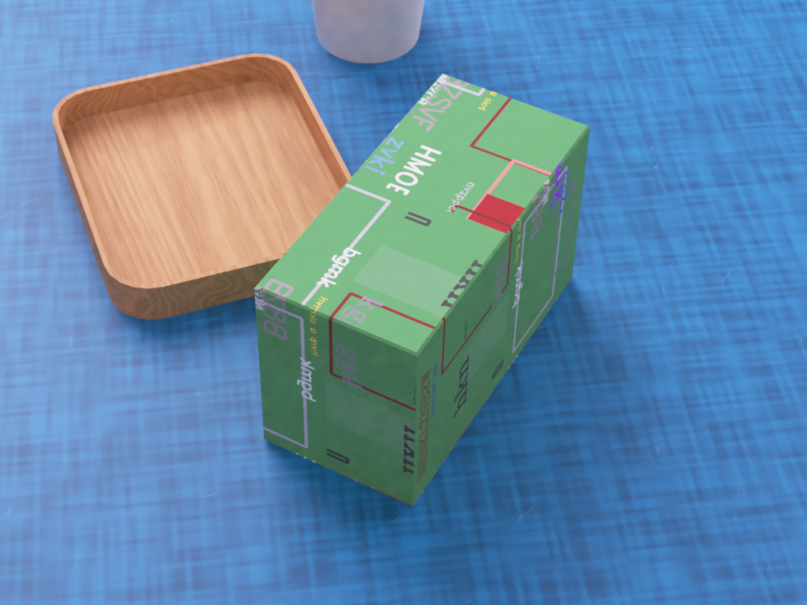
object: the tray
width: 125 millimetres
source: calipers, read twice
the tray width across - 125 millimetres
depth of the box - 664 millimetres
